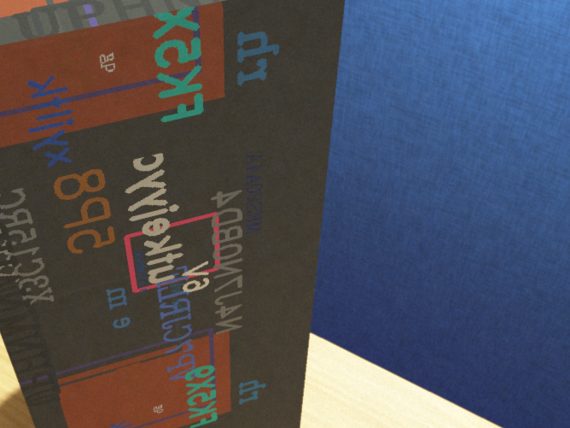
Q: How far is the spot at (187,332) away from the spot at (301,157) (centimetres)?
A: 5.6cm
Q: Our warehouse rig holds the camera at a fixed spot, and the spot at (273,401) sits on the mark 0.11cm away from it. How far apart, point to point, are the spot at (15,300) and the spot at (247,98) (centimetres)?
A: That's roughly 6.3cm.
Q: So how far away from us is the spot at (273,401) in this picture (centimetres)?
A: It looks closer to 25.1cm, so I'd double-check that 0.11cm.
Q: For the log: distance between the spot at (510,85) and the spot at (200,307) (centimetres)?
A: Close to 48.4cm.
